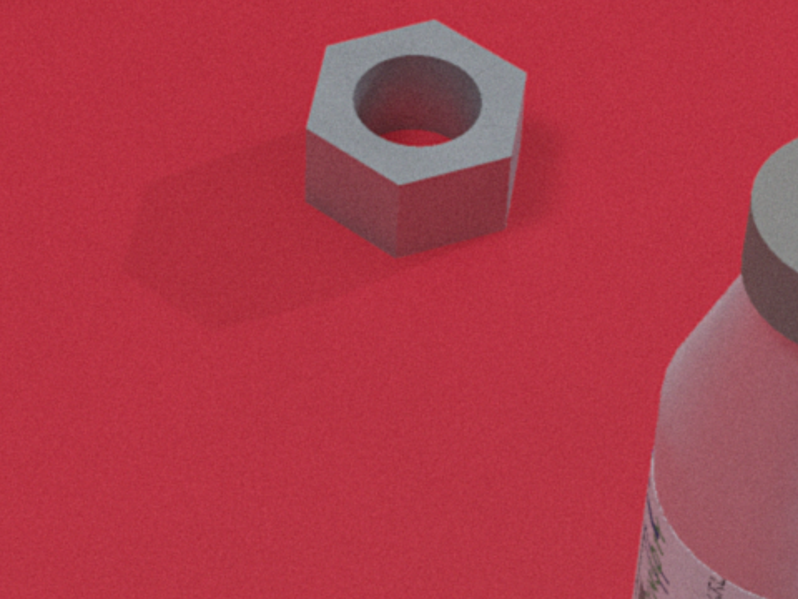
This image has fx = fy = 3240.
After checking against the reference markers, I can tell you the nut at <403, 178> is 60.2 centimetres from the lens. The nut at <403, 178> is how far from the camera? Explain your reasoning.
Distance from the camera = 60.2 cm (your figure)
Answer: 60.2 cm
